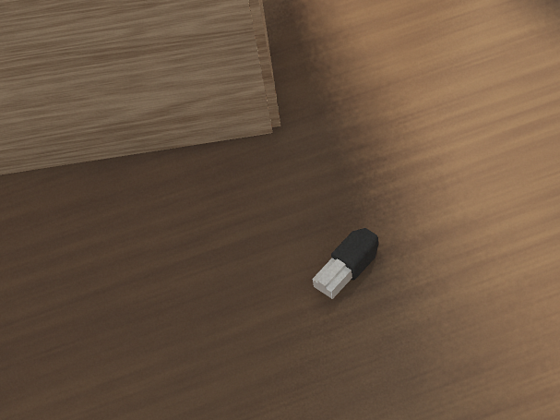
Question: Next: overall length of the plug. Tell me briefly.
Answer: Roughly 3.8 cm at its longest.

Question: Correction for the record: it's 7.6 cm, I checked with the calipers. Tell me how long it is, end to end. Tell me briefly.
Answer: 7.6 cm.

